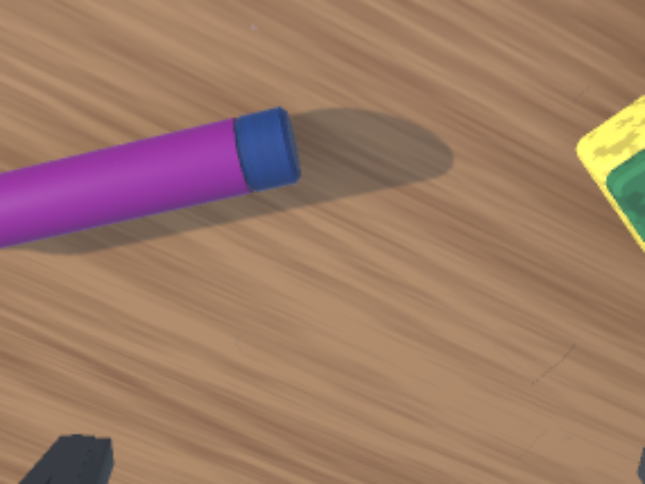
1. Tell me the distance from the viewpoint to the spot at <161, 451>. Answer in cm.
20
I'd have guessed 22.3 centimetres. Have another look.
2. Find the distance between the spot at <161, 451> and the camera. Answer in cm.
20
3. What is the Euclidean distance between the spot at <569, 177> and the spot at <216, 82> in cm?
7.5
